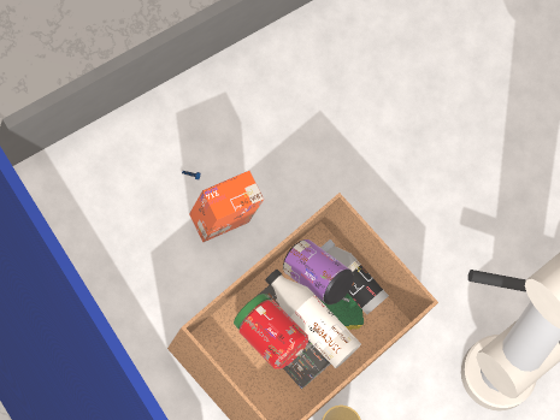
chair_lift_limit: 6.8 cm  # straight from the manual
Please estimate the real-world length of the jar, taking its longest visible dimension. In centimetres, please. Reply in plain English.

close to 12 cm

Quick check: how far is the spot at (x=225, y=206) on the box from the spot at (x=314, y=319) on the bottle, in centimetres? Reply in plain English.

~25 cm

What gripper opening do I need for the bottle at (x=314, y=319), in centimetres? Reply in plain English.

It measures about 5 cm.

